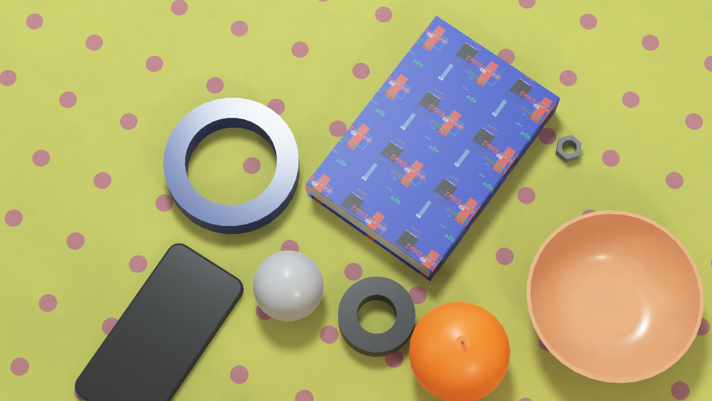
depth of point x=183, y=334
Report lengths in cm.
121.5
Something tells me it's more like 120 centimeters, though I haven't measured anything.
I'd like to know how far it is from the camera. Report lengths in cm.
121.5
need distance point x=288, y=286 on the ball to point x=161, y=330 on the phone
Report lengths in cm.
11.7
